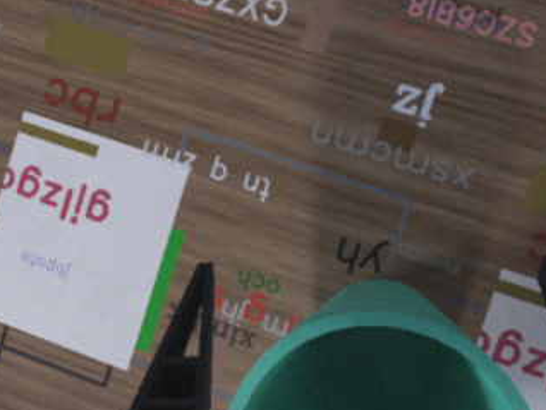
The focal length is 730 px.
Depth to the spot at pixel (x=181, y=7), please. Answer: 26.4 centimeters.
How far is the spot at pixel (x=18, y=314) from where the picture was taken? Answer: 27.9 centimeters.
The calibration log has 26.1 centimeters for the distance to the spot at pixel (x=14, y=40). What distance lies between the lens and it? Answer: 26.1 centimeters.
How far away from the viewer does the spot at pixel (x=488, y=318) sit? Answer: 24.1 centimeters.
